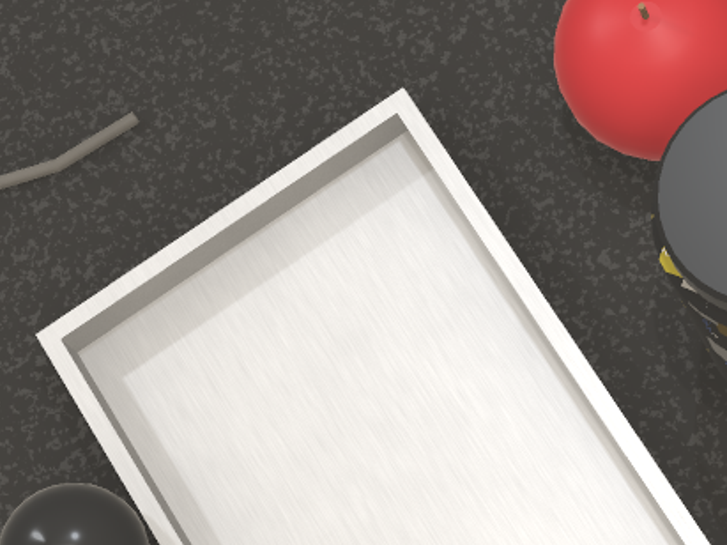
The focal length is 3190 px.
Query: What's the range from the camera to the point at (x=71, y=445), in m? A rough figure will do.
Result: 1.23 m
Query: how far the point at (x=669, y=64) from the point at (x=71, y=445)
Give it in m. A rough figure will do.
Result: 0.28 m
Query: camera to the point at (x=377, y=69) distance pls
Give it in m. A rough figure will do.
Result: 1.25 m
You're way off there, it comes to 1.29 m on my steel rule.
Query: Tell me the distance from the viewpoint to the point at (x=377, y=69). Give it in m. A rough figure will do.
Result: 1.29 m
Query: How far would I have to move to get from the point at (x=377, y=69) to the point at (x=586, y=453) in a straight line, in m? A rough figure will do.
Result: 0.18 m
